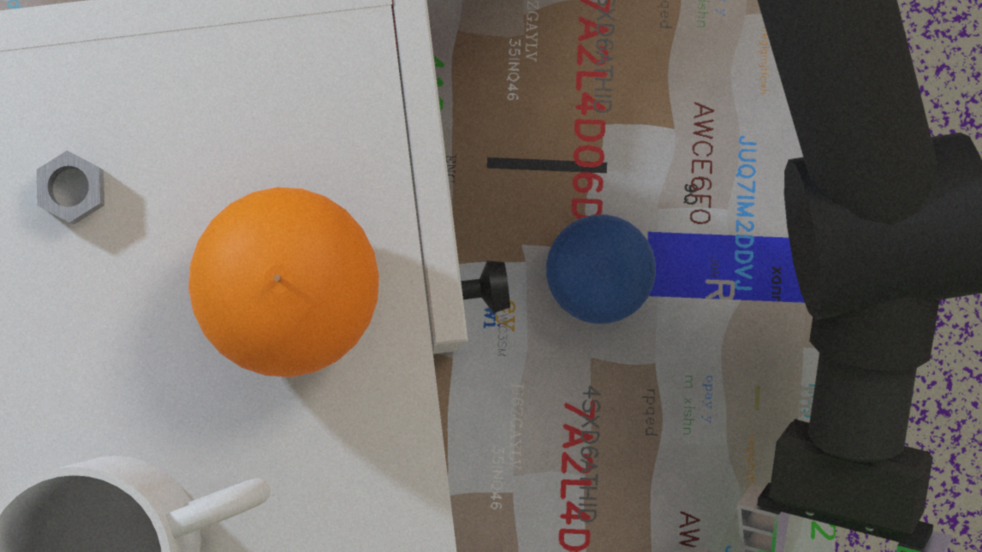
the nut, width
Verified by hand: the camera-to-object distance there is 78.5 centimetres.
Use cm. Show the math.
Distance = 78.5 cm (given)
Endpoints: (36, 169), (103, 205)
Apparent size = sqrt((103 - 36)**2 + (205 - 169)**2) = 76 px
Focal length ~ 2340 px
Physical size = distance * apparent size / focal length = 78.5 * 76 / 2340 = 2.5 cm
